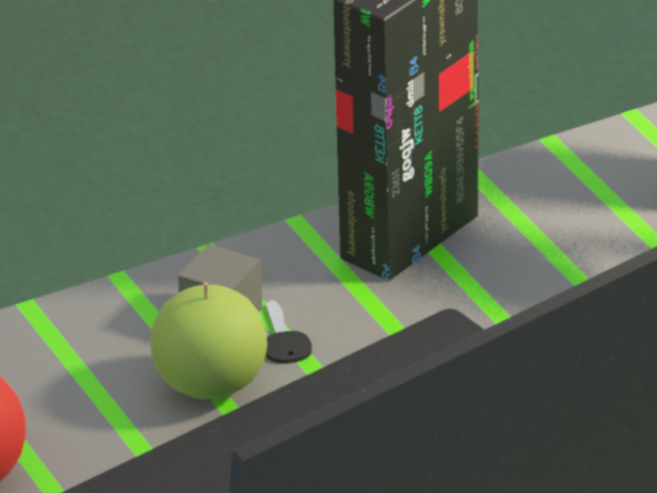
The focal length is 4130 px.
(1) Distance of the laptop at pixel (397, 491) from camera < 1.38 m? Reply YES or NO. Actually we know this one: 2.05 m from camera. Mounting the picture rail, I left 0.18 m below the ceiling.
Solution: NO
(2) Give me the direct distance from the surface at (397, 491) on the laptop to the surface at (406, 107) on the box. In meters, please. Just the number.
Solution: 0.38
